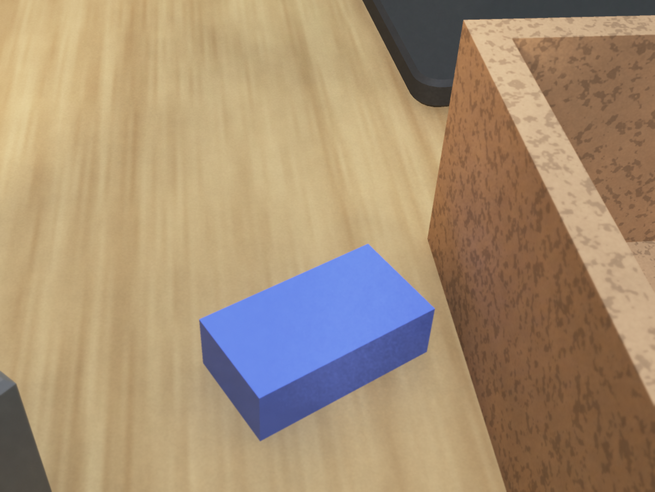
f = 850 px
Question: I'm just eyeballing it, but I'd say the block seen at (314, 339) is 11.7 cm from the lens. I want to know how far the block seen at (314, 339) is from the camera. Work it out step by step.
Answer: Real span ≈ 5.6 cm
Edges: (219, 385), (409, 283)
Apparent span = √((409 - 219)² + (385 - 283)²) = 216 px
Distance = focal length · real span / apparent span = 850 · 5.6 / 216 = 22.0 cm
